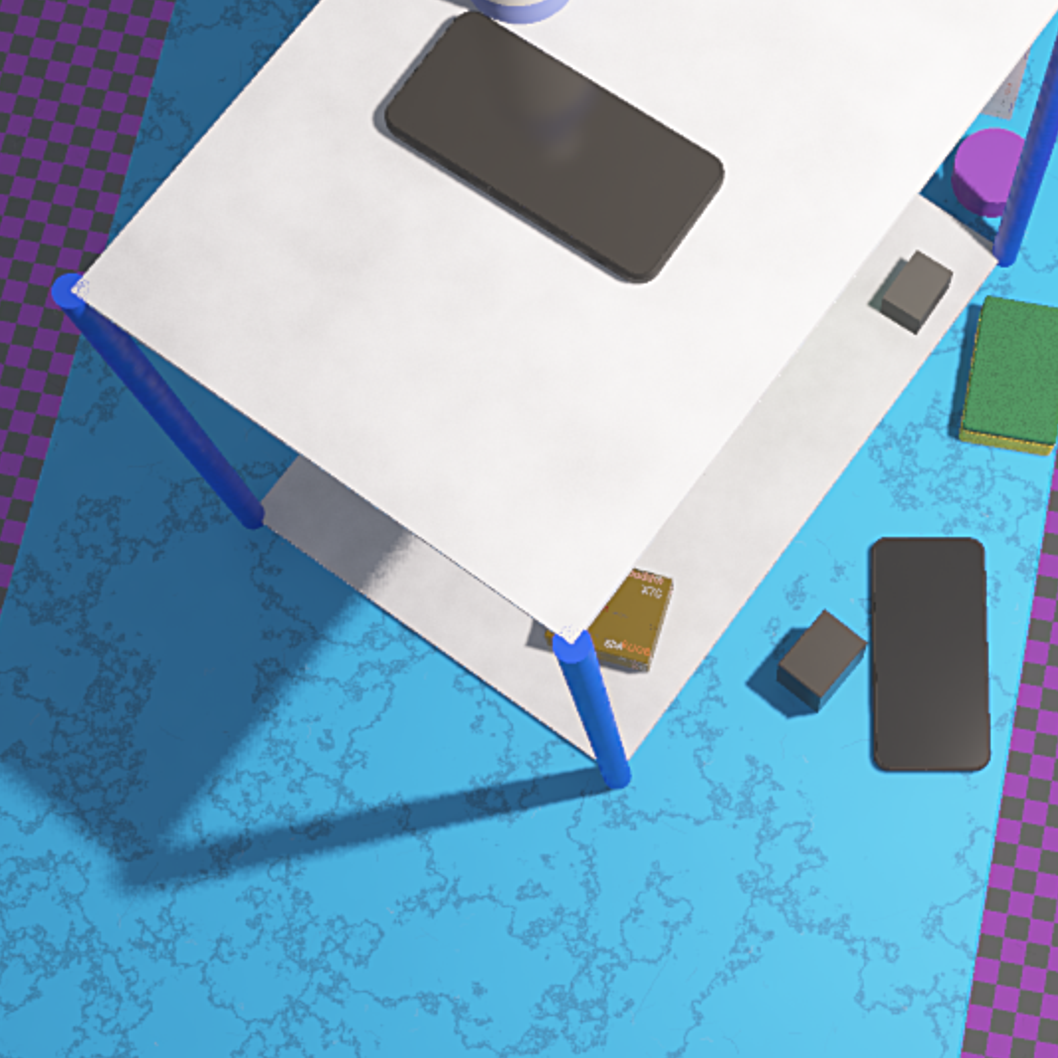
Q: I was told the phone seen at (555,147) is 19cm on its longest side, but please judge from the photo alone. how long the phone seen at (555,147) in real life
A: approx. 14.7cm
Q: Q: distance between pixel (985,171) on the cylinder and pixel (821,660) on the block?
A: approx. 34.4cm
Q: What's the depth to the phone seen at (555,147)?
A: approx. 83.7cm
